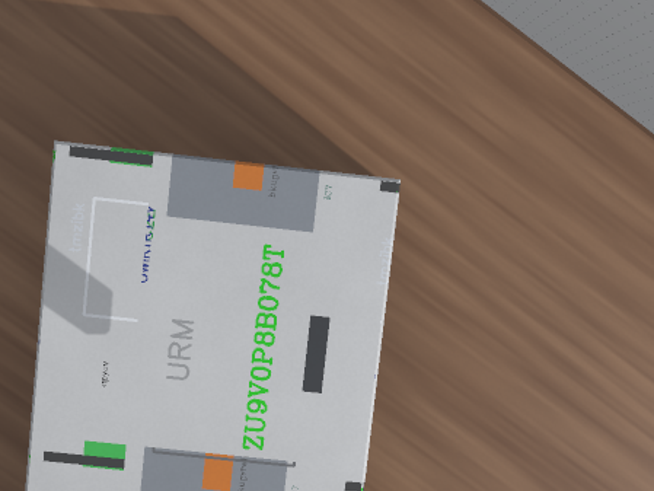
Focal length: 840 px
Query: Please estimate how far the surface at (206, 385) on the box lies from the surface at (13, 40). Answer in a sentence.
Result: The vector from the surface at (206, 385) on the box to the surface at (13, 40) has a length of 11.5 cm.
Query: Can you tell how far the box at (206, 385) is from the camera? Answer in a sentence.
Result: The box at (206, 385) sits 20.8 cm from the camera.
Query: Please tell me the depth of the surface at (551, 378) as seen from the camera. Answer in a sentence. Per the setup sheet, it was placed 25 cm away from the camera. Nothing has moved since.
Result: The distance from the camera to the surface at (551, 378) is 25 cm.
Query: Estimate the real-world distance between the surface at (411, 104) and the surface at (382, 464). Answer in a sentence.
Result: A straight line from the surface at (411, 104) to the surface at (382, 464) would be 10.7 cm long.
